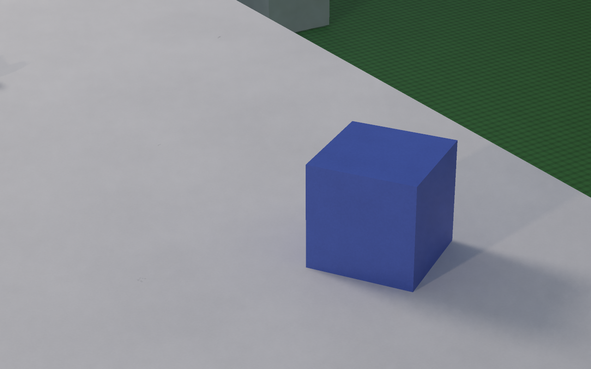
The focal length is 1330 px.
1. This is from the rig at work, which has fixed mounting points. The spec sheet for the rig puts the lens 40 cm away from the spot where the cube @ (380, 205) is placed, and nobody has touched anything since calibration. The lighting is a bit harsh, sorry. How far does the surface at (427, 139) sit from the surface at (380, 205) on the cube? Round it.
Around 3 cm
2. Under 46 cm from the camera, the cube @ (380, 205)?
Yes
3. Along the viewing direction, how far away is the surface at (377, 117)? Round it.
Around 53 cm
